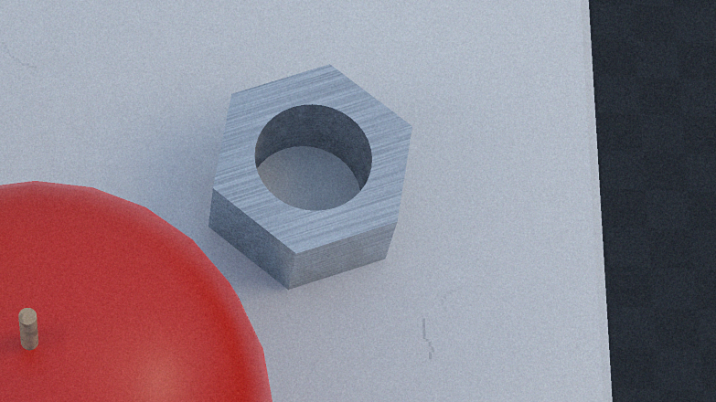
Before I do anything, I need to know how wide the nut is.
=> 3.2 cm
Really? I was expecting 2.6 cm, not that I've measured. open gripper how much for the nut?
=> 3.2 cm
